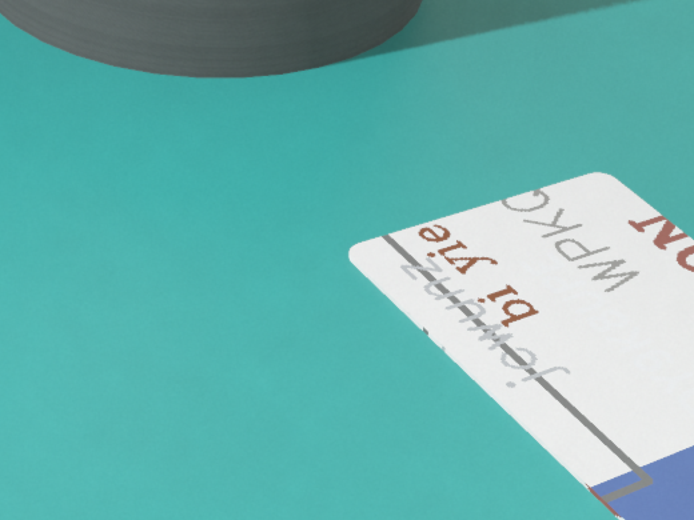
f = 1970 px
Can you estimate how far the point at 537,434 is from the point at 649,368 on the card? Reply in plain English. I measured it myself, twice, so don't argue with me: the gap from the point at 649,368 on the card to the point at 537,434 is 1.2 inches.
Straight line: 1.2 inches.
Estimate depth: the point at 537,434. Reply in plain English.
Depth: 13.6 inches.
